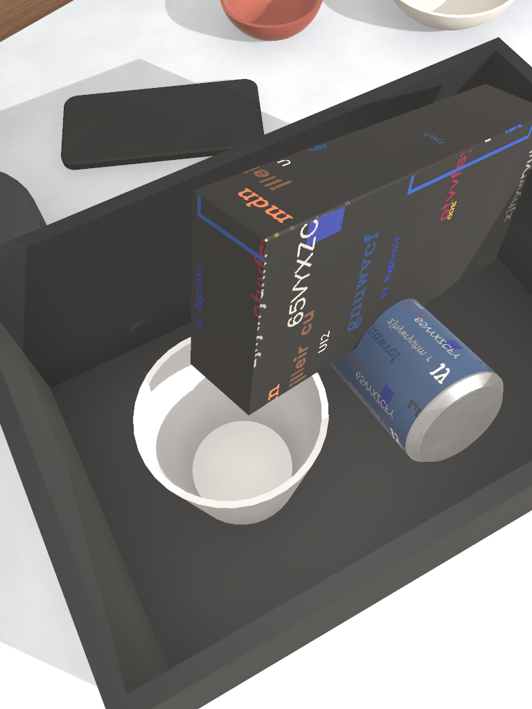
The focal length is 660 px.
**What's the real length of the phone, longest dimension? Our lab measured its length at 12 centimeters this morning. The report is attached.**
12 centimeters

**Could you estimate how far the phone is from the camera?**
40 centimeters

